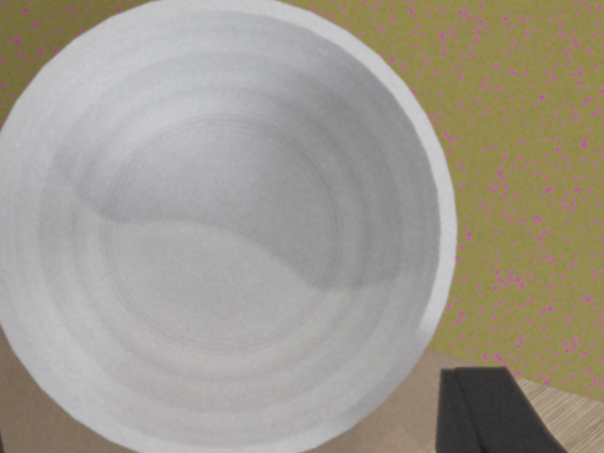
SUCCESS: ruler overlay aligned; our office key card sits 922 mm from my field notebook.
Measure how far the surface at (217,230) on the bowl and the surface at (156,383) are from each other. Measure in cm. about 3.3 cm
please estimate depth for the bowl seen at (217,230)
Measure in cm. about 14.5 cm
